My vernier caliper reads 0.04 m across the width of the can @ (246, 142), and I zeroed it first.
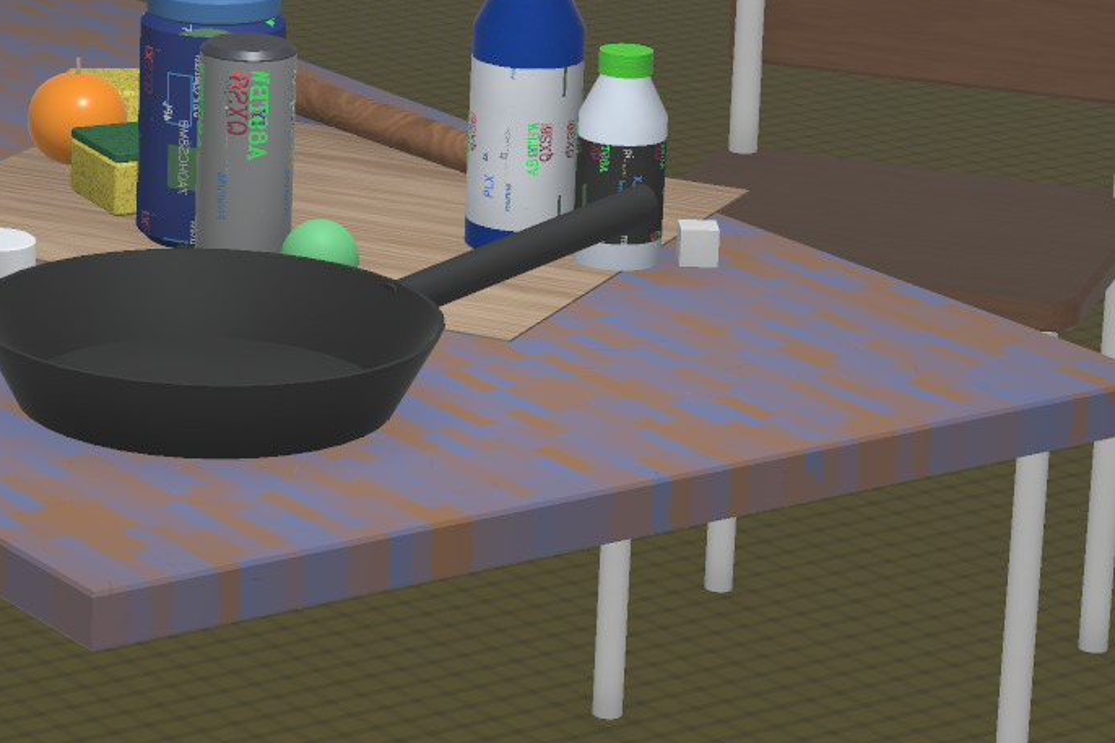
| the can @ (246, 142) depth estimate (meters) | 1.87 |
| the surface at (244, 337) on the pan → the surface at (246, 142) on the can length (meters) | 0.1 |
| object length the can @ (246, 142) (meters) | 0.09 |
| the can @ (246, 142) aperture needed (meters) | 0.04 |
